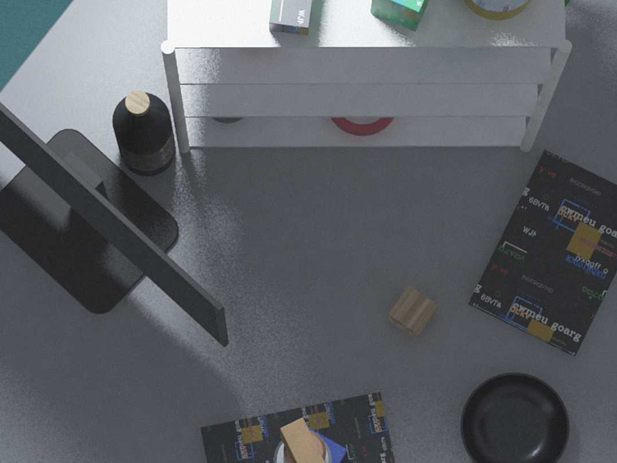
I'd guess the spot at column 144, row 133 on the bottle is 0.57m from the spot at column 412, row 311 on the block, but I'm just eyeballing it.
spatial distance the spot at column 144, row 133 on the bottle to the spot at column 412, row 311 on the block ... 0.44m
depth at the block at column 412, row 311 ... 4.05m
